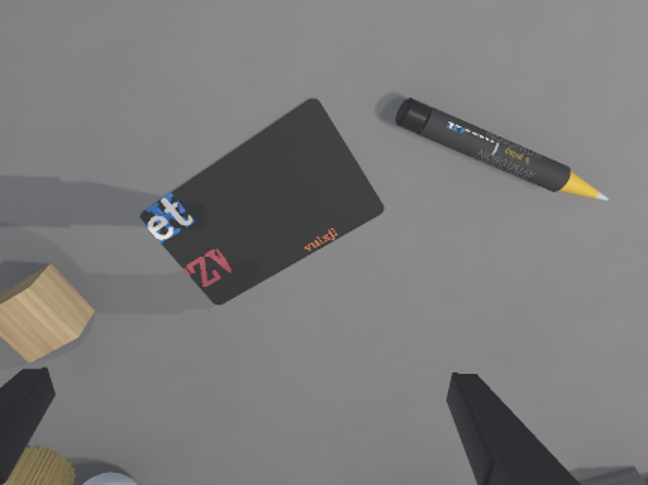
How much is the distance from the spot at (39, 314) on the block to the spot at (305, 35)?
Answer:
5.9 in
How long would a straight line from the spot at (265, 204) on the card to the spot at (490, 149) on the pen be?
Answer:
3.4 in
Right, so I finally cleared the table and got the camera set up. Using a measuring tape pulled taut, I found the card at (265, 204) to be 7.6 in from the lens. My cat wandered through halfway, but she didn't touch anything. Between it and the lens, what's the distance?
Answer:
7.6 in
